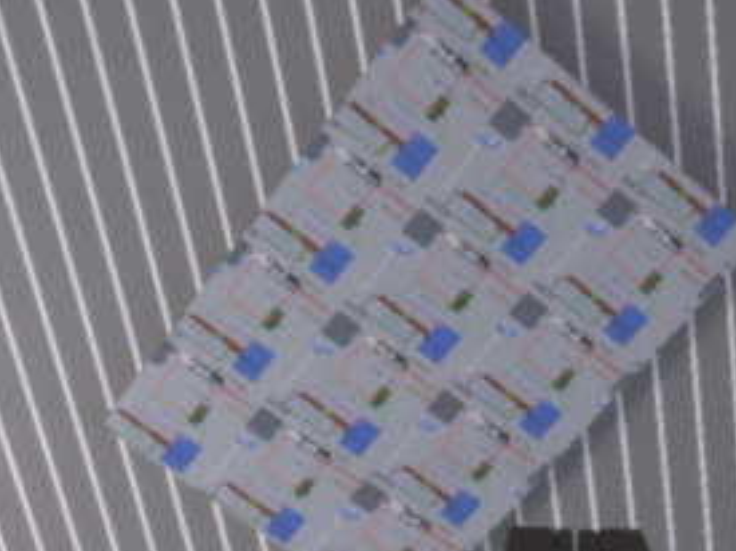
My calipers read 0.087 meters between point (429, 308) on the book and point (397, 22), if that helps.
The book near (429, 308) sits 0.34 meters from the camera.
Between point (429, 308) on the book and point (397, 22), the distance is 0.087 meters.
